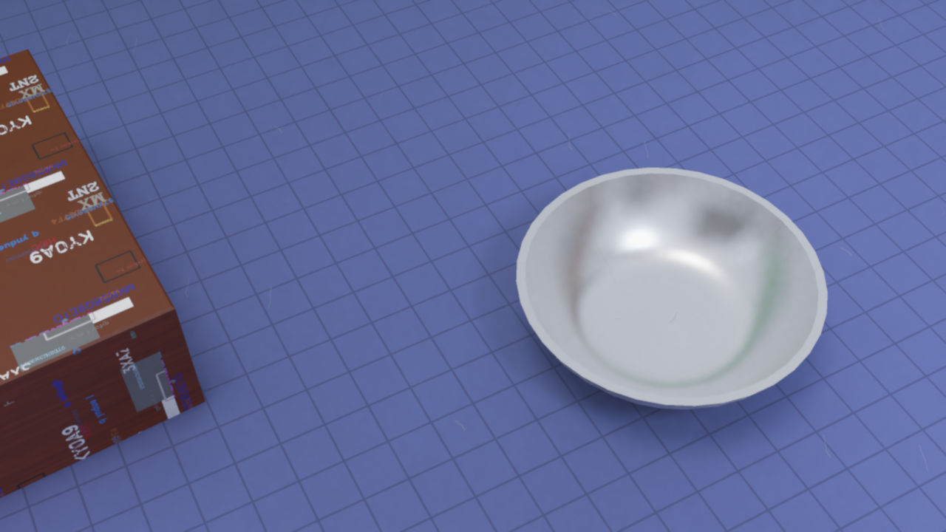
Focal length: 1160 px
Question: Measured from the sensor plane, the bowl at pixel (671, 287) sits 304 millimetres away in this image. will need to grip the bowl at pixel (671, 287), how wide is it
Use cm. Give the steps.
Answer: Distance from the camera = 30.4 cm (as stated)
Opposite edges: (518, 288), (826, 288)
Size in the image = 826 - 518 = 308 px
Real size = distance from the camera * size in the image / focal length = 30.4 * 308 / 1160 = 8.1 cm
